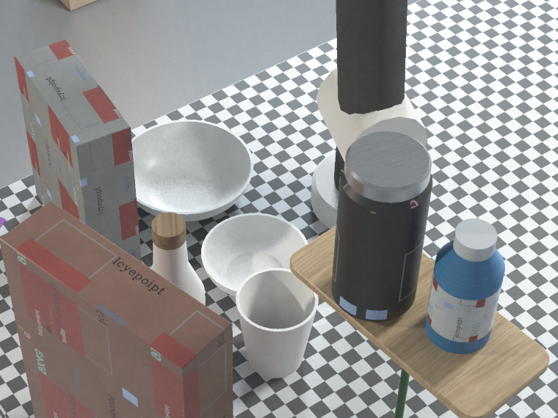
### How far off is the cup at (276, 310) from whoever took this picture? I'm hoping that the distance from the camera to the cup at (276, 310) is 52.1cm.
around 131.7cm

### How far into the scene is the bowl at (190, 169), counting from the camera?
around 150.2cm

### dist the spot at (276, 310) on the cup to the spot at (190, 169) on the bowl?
around 25.8cm

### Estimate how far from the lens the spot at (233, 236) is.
around 141.1cm

